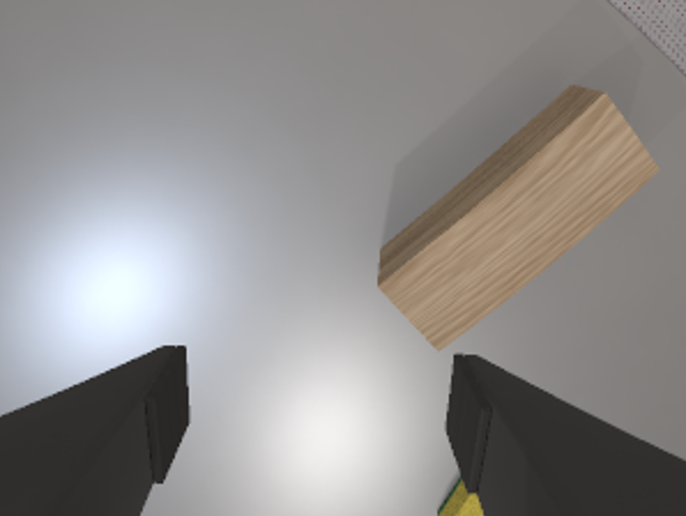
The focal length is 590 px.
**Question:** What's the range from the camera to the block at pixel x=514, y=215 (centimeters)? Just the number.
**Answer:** 27.5

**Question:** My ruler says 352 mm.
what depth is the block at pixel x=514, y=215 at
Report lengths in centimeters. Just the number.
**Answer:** 35.2

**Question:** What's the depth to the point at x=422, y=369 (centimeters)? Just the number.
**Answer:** 47.9

